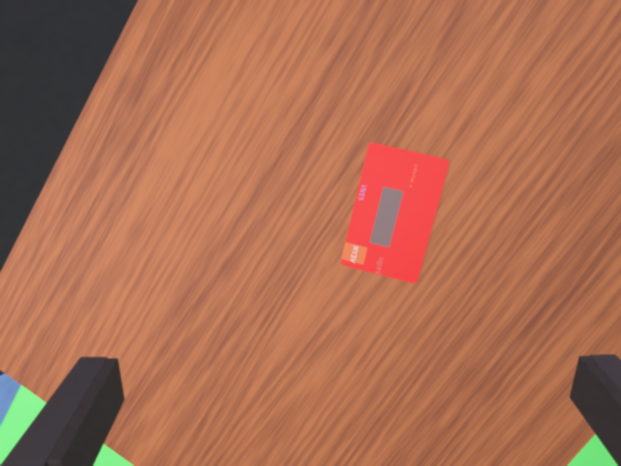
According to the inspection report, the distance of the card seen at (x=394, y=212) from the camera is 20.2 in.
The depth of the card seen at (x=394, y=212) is 20.2 in.
